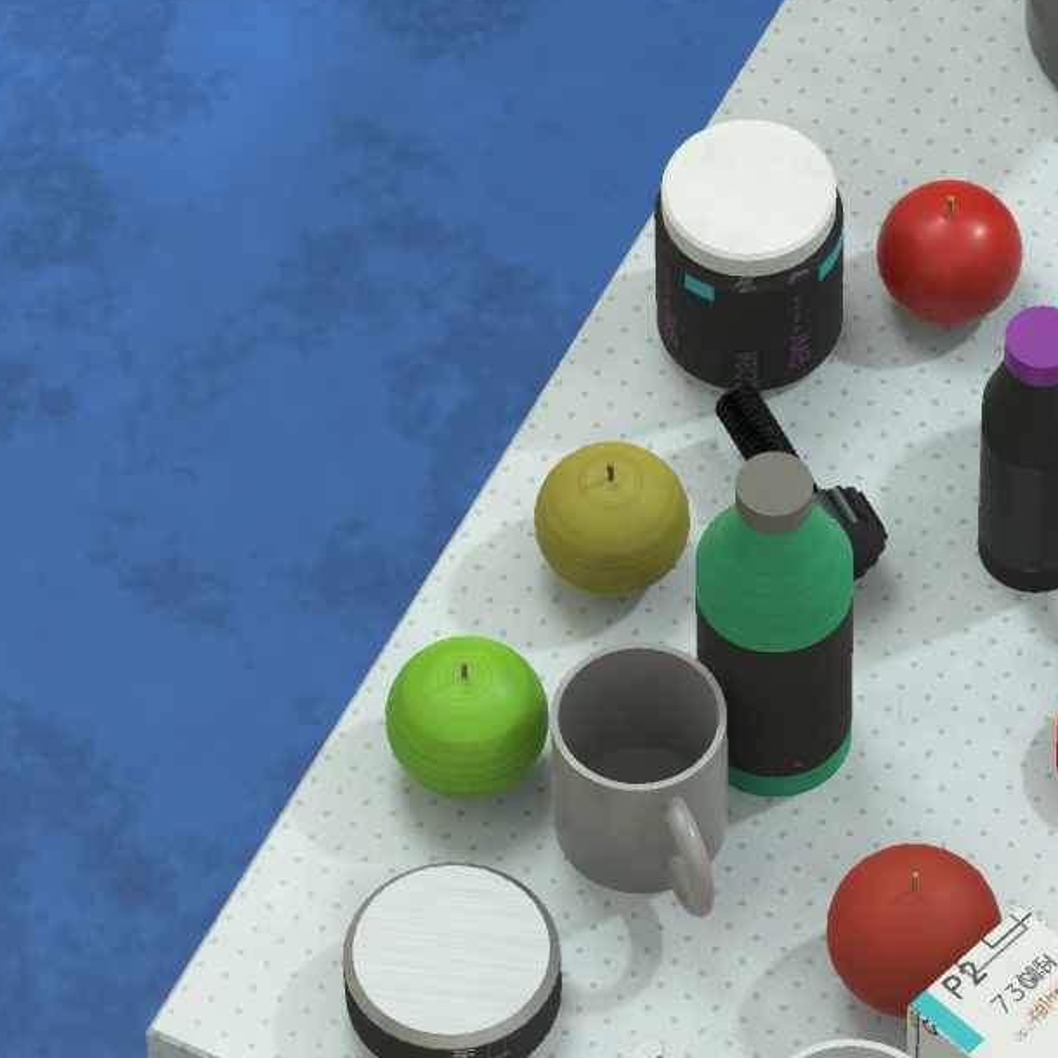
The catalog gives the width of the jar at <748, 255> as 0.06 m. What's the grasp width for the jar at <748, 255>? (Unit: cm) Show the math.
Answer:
Physical span ≈ 6.0 cm, as given
So the width is 6.0 cm.
